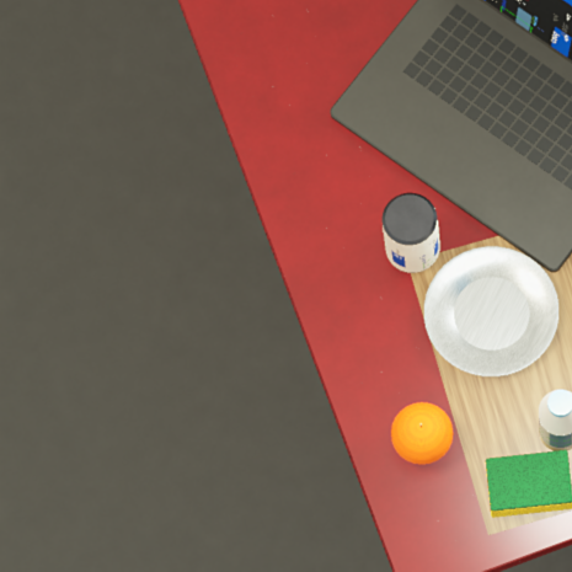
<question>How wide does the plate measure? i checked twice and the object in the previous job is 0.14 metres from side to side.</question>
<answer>0.16 metres</answer>
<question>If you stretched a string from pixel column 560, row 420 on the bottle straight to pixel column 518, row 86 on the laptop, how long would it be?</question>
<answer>0.47 metres</answer>
